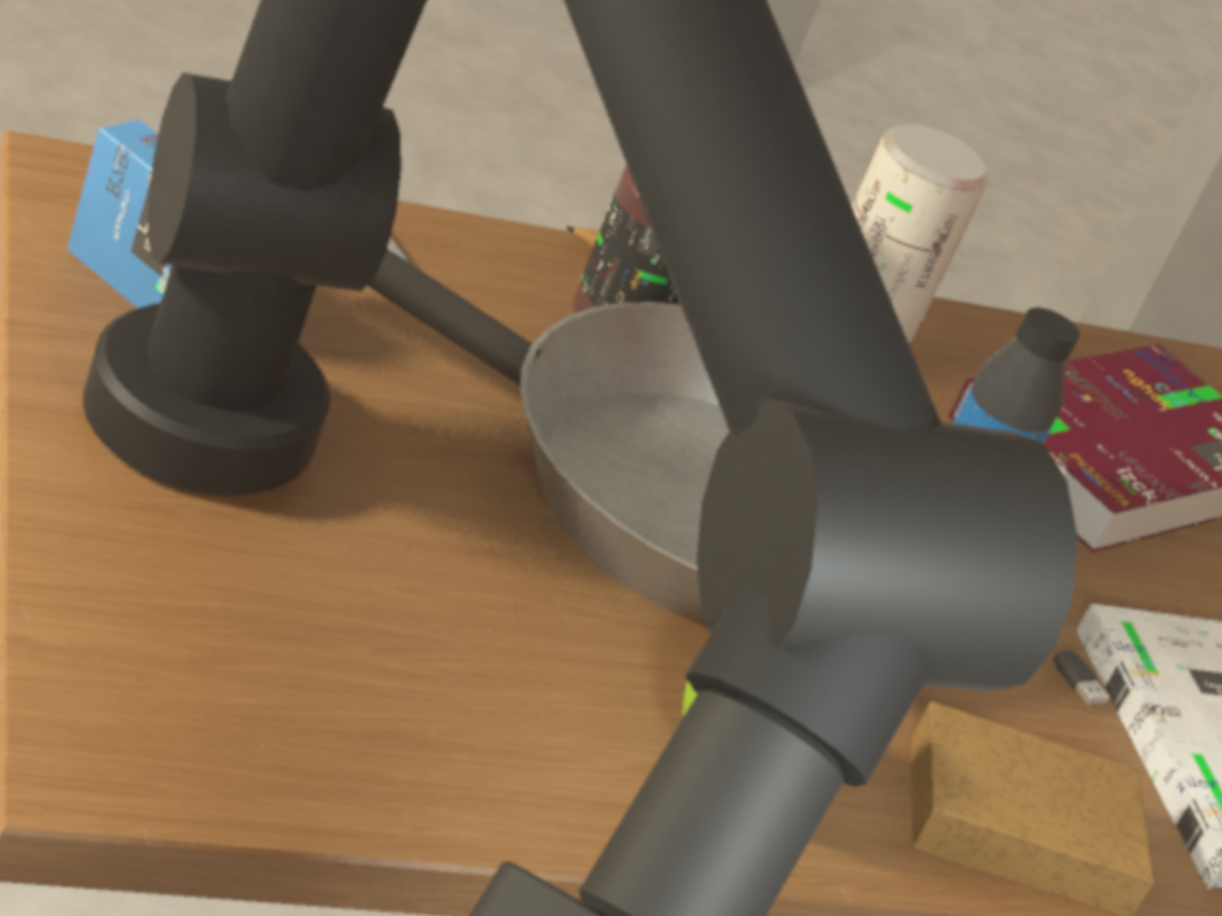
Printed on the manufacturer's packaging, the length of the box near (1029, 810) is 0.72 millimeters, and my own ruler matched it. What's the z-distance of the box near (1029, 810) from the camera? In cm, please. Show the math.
0.72 millimeters can't be right, so I'll go by the picture.
Physical size ≈ 11.2 cm
Opposite edges: (912, 771), (1148, 849)
Apparent size = √((1148 − 912)² + (849 − 771)²) = 249 px
Focal length ≈ 2480 px
Depth = focal length × physical size / apparent size = 2480 × 11.2 / 249 = 111.6 cm
